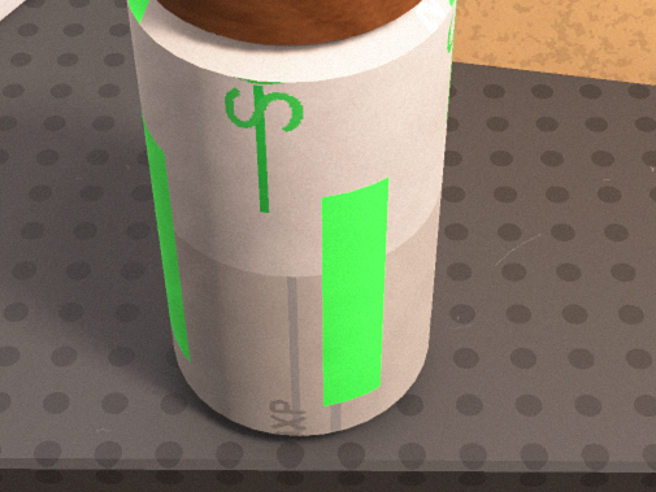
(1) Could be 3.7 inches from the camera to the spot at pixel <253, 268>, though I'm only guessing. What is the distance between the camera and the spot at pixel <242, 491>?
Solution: Approximately 14.4 inches
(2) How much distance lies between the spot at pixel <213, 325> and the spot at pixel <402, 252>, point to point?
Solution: Approximately 2 inches
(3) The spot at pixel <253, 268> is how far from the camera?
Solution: Approximately 12.2 inches
